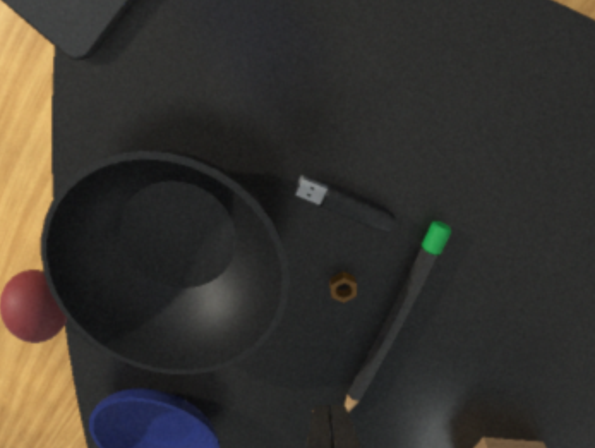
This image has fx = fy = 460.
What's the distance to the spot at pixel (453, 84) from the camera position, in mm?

About 188 mm

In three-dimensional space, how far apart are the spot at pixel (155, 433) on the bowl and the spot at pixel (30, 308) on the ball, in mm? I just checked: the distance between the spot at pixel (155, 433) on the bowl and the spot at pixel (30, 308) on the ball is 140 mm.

140 mm

